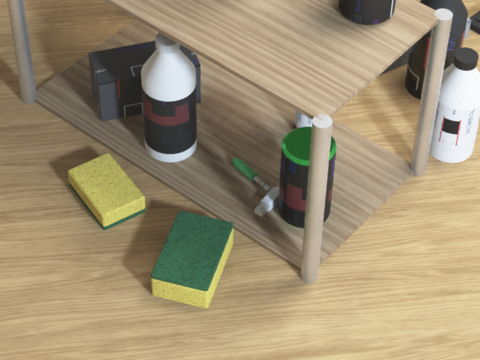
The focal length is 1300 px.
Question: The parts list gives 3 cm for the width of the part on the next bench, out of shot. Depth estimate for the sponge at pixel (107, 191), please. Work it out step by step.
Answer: Actual size ~ 6.6 cm
Endpoints: (85, 207), (127, 175)
Size in pixels = sqrt((127 - 85)**2 + (207 - 175)**2) = 53 px
Distance from the camera = focal length * actual size / size in pixels = 1300 * 6.6 / 53 = 161.9 cm
